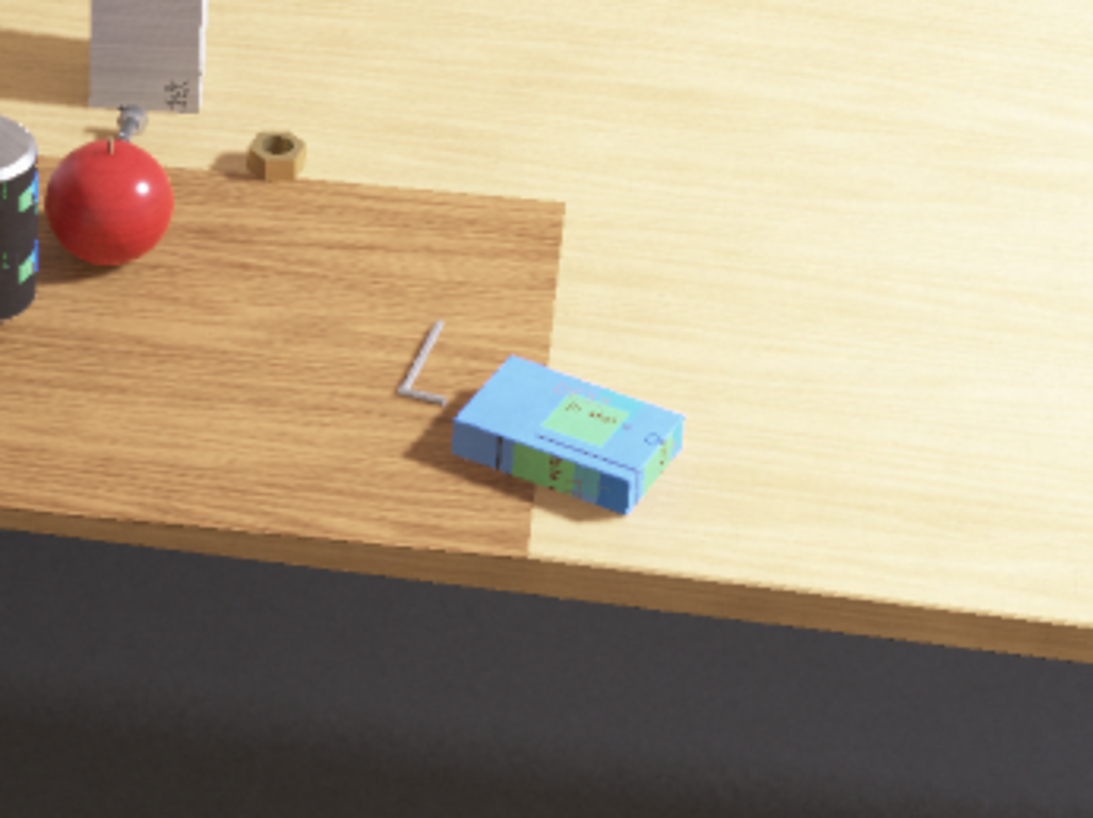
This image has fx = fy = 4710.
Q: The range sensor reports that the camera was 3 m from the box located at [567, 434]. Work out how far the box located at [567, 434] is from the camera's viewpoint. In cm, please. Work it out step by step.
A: Depth: about 300.0 cm (as stated)
So the depth is 300.0 cm.
